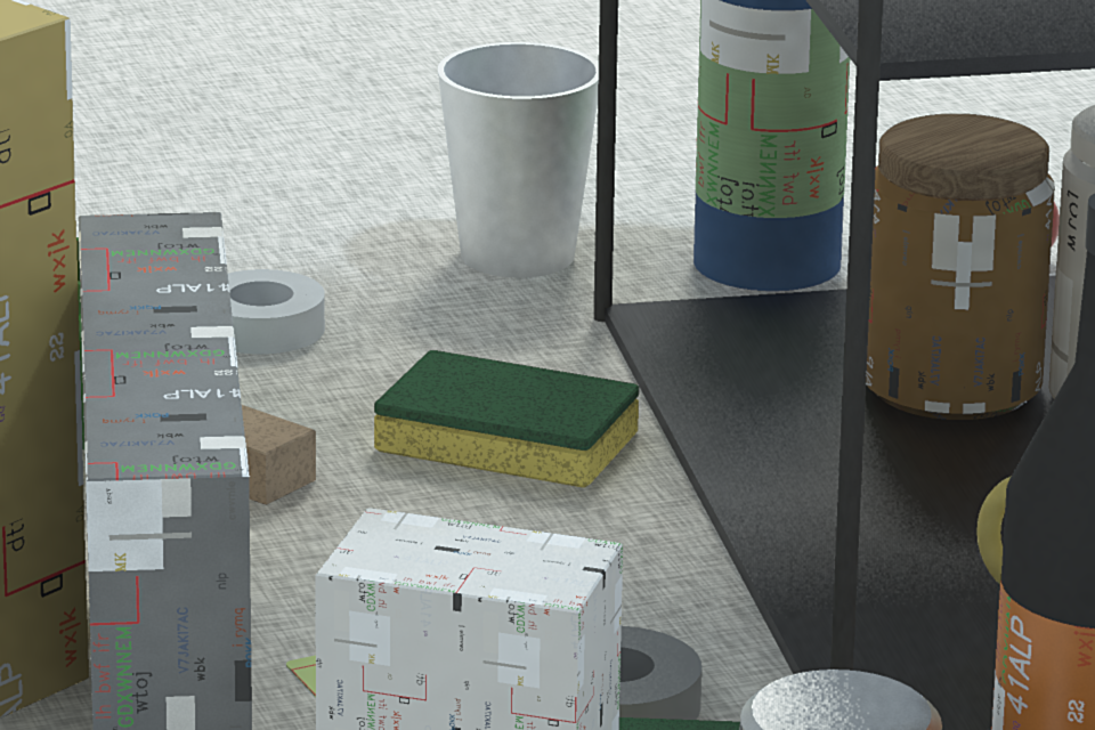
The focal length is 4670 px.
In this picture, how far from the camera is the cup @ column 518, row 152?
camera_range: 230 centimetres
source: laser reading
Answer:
230 centimetres
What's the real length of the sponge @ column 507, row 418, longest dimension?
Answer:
12 centimetres
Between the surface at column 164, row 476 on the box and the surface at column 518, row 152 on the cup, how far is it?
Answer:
64 centimetres
